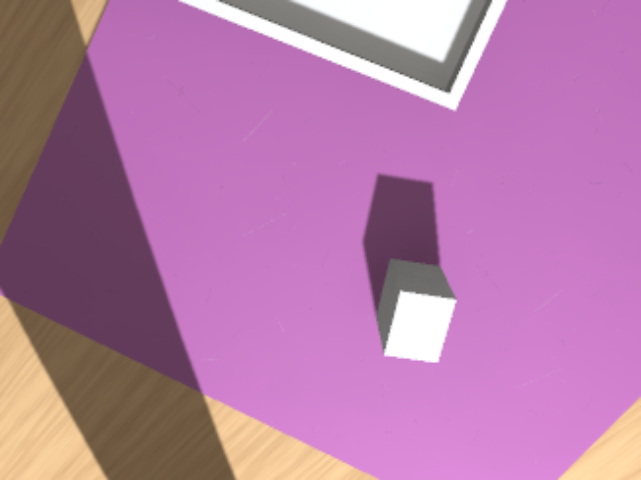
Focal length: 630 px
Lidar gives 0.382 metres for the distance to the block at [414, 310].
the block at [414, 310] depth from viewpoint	0.382 metres.
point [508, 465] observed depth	0.49 metres.
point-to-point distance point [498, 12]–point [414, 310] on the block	0.173 metres.
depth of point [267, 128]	0.389 metres.
